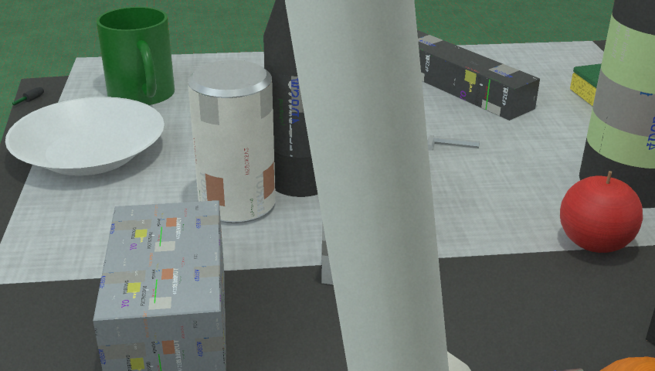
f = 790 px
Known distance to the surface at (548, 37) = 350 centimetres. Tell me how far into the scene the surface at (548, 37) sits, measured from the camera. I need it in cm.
350 cm.
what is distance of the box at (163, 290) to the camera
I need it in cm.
63.7 cm.
